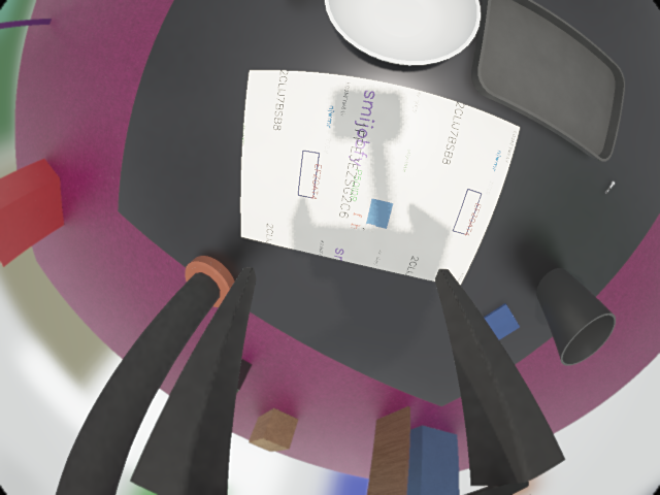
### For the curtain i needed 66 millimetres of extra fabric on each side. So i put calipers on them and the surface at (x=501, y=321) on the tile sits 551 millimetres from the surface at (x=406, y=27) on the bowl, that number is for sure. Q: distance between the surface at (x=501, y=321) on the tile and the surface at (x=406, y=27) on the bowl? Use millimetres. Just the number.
551

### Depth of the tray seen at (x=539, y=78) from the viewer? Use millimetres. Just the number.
218

